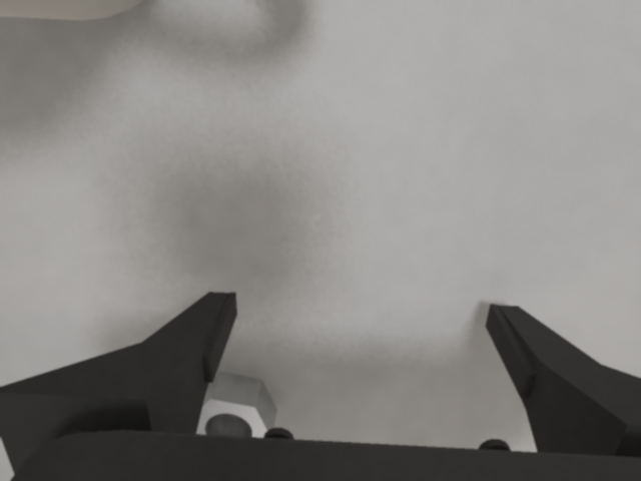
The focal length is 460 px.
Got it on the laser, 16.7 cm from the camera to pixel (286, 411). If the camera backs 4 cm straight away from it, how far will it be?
20.7 cm.

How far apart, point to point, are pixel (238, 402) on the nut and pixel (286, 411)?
~2.5 cm.

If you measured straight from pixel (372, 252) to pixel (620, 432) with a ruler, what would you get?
~7.7 cm.

